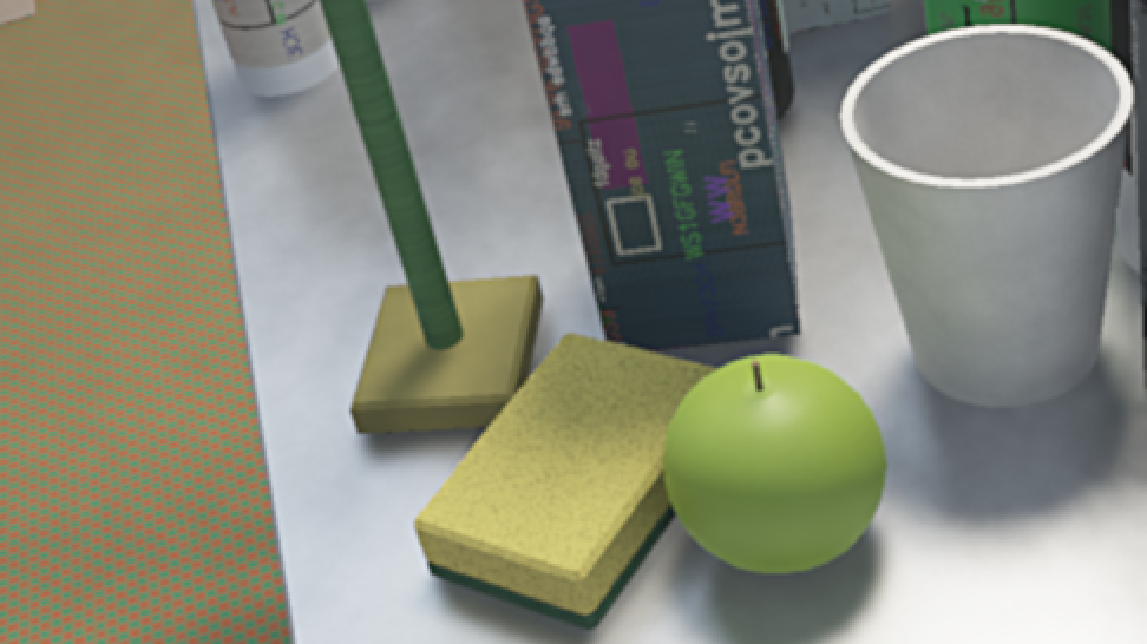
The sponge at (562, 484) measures 66 mm across.
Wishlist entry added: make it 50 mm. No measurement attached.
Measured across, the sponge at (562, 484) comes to 66 mm.
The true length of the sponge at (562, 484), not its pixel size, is 99 mm.
